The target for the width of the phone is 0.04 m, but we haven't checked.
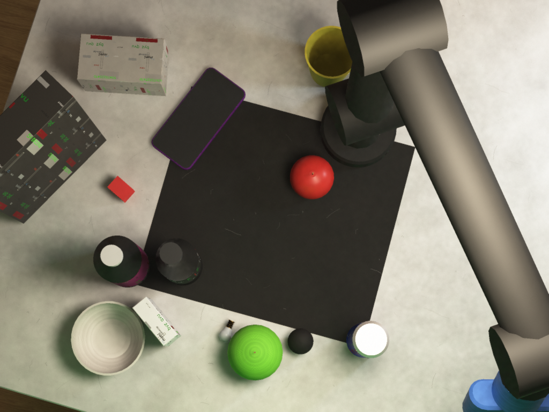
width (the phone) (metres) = 0.08
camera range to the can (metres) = 1.58
